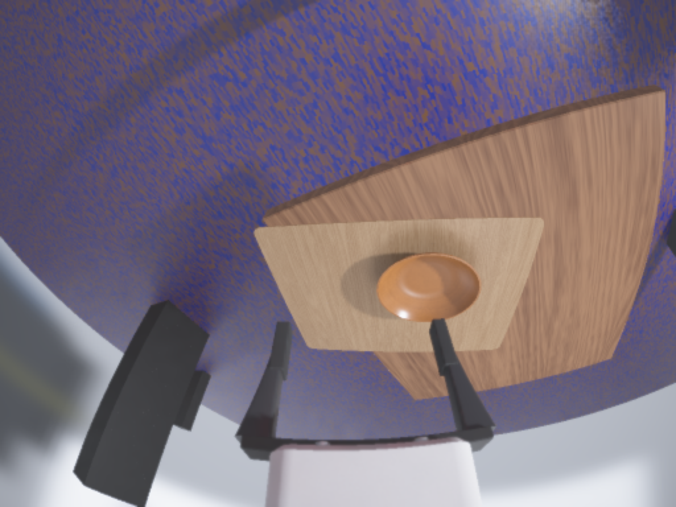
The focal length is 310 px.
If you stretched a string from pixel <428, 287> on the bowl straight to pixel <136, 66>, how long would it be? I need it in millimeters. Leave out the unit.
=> 1394
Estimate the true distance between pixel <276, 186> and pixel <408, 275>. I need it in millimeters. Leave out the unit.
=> 971
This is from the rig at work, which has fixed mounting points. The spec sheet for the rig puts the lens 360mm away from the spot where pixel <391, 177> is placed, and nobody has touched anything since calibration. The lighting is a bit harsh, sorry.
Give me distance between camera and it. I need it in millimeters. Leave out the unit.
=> 360
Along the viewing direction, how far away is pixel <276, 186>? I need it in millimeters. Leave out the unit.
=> 1245
